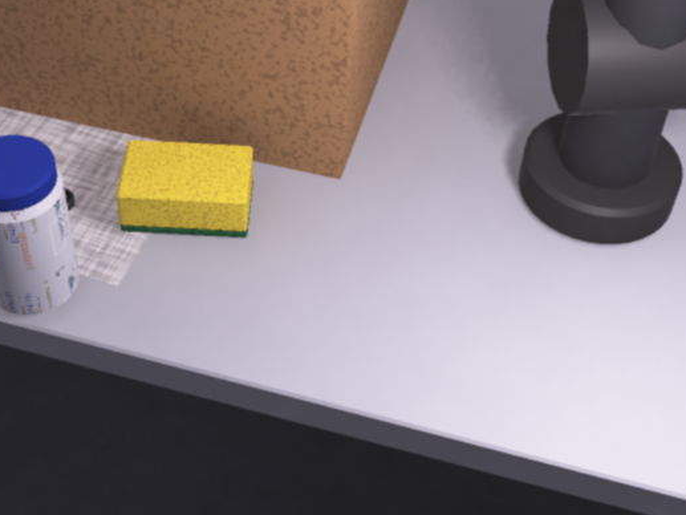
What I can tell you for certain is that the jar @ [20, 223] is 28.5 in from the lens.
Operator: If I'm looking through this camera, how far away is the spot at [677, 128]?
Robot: 37.5 in
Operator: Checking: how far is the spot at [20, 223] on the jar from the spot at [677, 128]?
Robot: 20.4 in
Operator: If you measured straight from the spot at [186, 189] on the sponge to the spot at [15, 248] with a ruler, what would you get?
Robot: 5.3 in
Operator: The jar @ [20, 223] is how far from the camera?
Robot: 28.5 in
